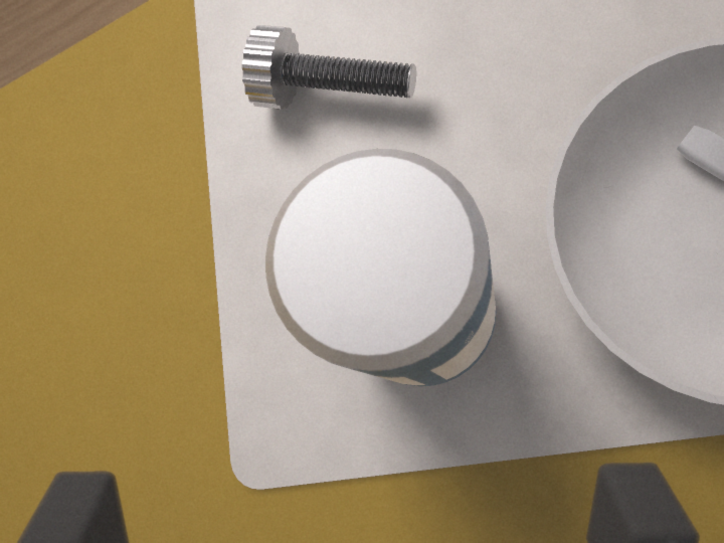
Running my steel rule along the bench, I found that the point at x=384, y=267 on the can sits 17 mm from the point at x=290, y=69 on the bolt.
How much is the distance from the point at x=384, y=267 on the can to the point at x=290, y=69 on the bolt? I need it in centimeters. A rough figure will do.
That 17 mm doesn't fit this picture. I'd estimate 17 cm.
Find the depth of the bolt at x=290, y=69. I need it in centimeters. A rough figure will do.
32 cm.
